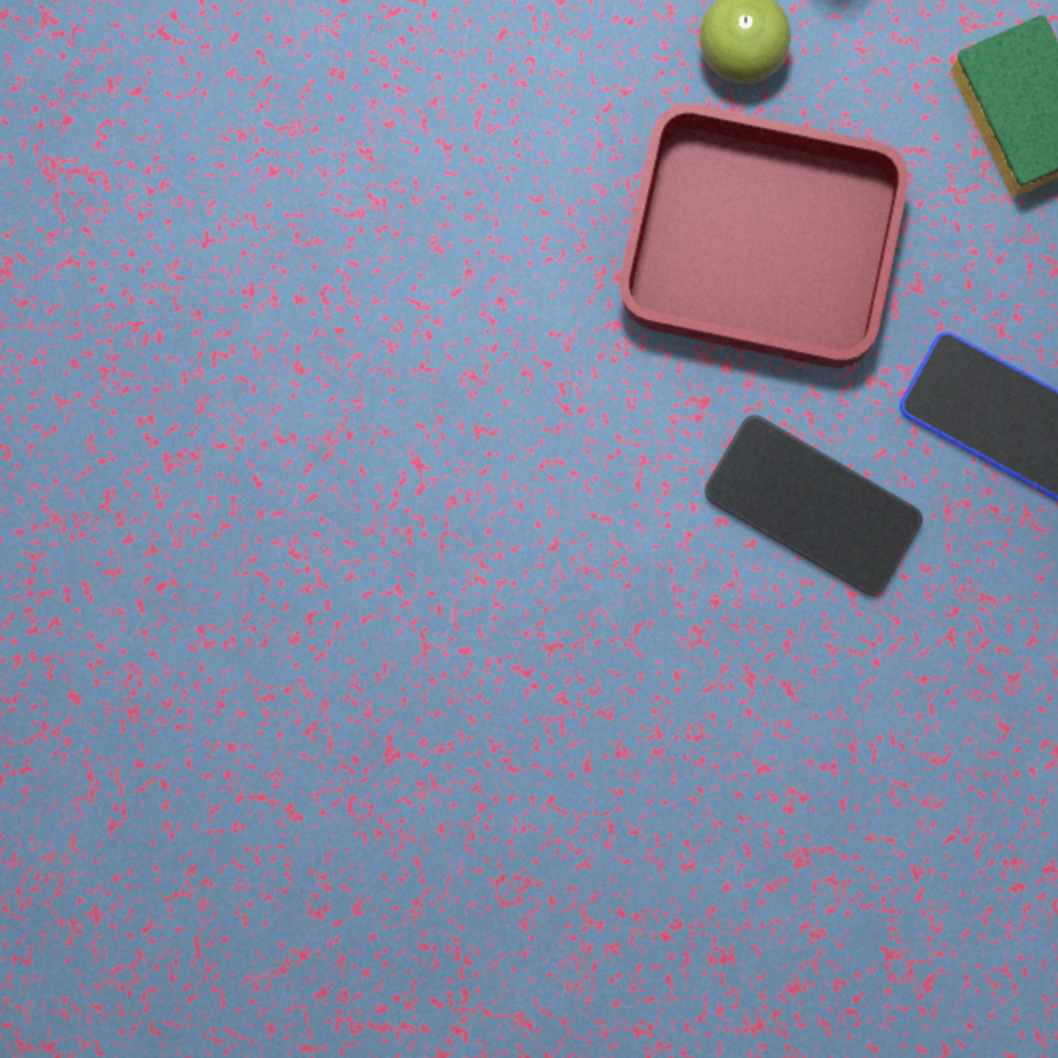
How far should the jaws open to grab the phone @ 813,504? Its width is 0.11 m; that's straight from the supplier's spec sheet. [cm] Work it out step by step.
Real size ≈ 11.0 cm (from the question)
So the width is 11.0 cm.
